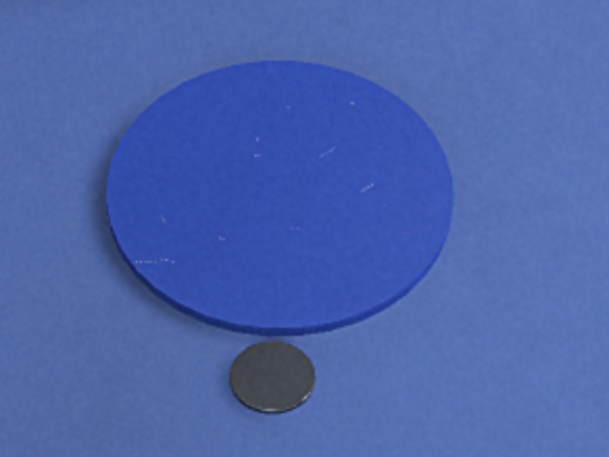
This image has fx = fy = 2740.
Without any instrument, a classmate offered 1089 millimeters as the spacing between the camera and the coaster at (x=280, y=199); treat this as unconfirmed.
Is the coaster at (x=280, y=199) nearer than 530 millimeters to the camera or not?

Nope.

